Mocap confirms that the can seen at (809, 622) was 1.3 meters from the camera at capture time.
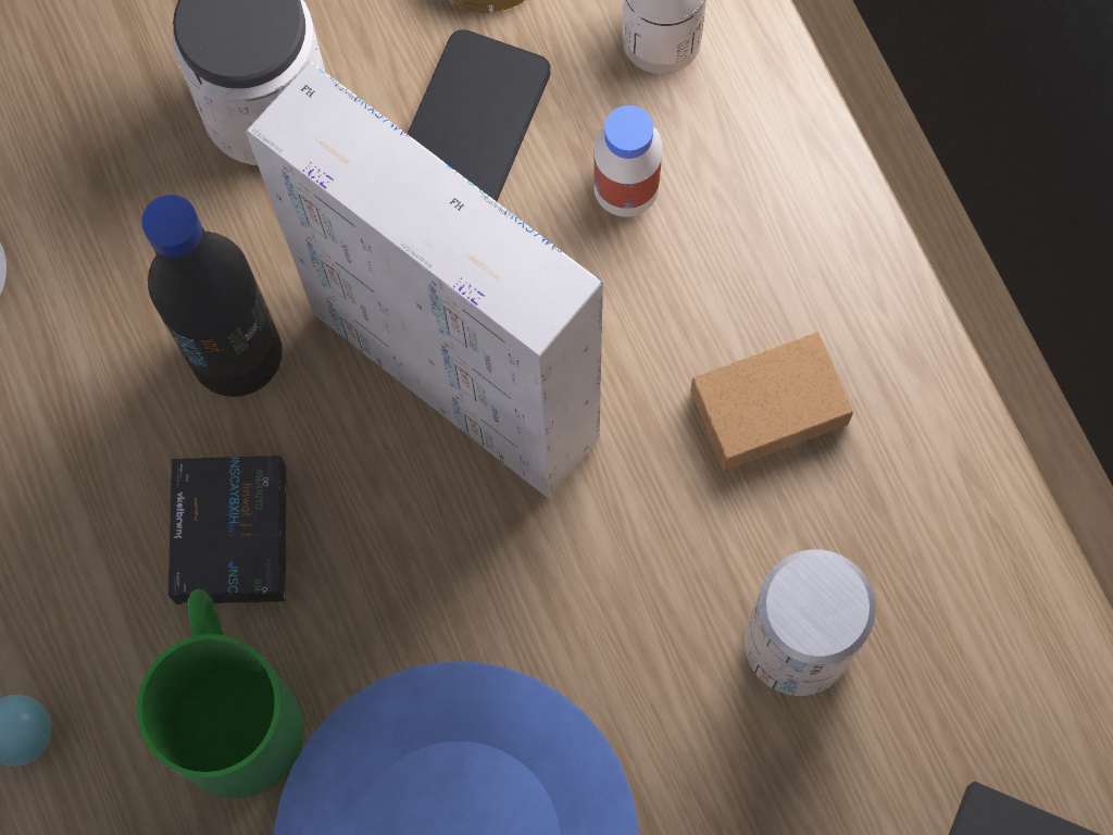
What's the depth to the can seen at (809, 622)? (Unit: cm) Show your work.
Depth = 130.0 cm (given)
There's nothing to calculate: the depth is 130.0 cm.
